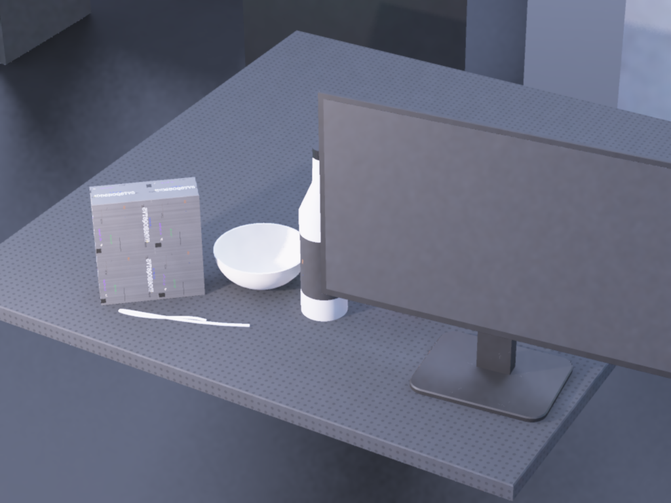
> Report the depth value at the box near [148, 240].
approx. 9.5 feet
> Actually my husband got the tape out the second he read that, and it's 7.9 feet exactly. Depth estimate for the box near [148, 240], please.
7.9 feet
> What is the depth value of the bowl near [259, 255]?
approx. 8.3 feet
